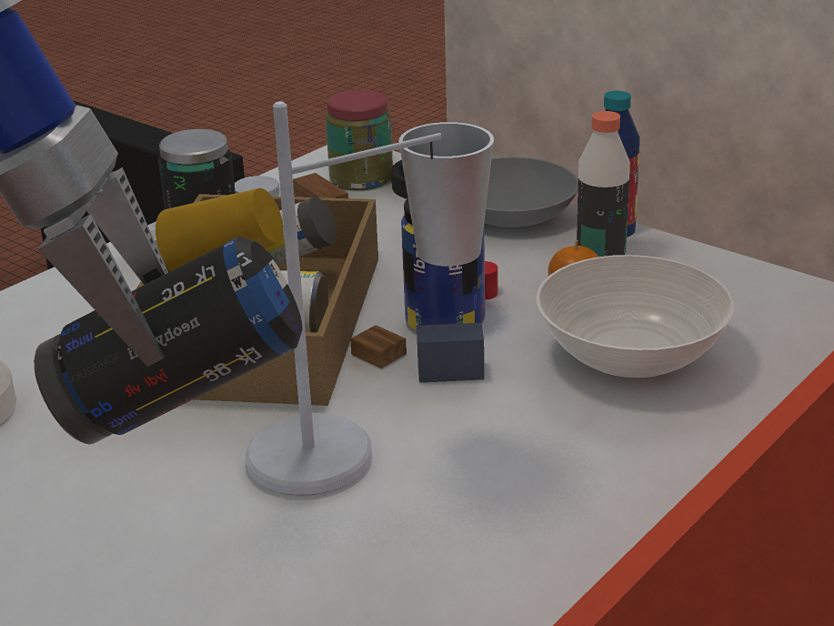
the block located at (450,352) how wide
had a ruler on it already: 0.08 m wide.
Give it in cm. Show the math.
Actual span ≈ 8.0 cm (given)
There's nothing to calculate: the width is 8.0 cm.
